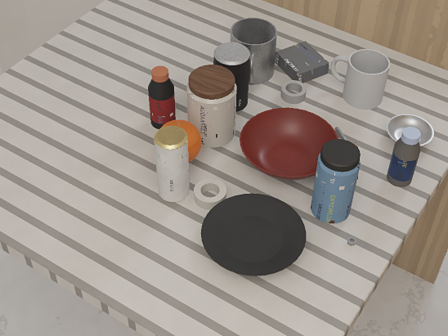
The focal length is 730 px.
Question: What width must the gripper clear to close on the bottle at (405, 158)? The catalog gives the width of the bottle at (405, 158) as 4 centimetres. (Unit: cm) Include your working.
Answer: Real size ≈ 4.0 cm (given)
So the width is 4.0 cm.
